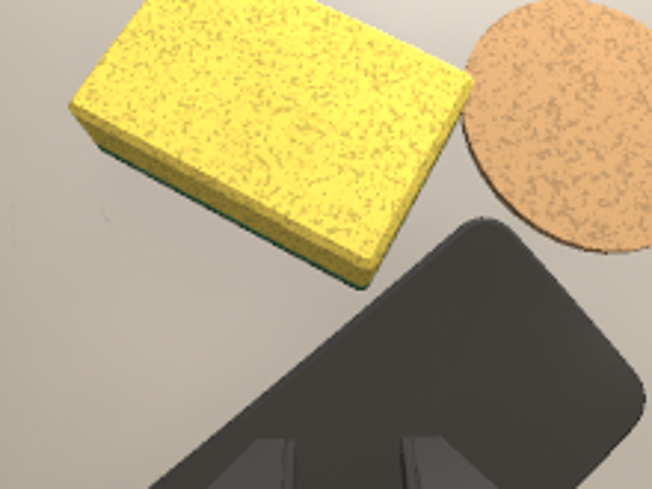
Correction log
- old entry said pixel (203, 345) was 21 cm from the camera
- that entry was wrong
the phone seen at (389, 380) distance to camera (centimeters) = 16
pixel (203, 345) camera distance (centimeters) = 17
